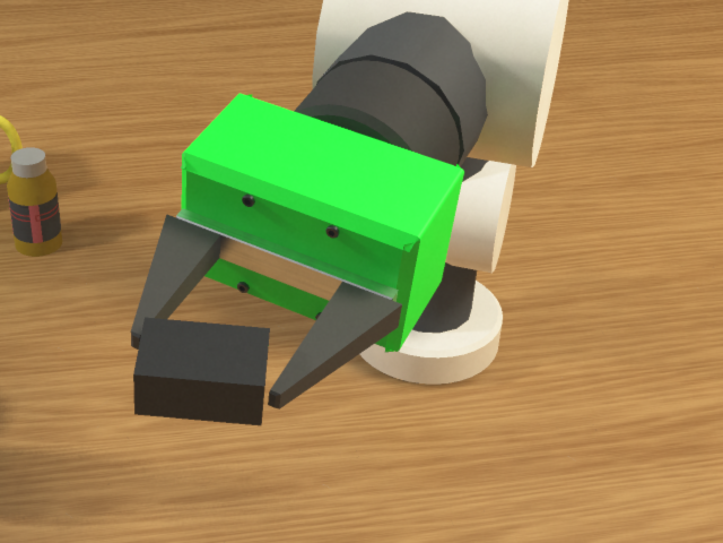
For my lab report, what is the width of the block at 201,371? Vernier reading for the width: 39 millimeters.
39 millimeters

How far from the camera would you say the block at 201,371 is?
366 millimeters

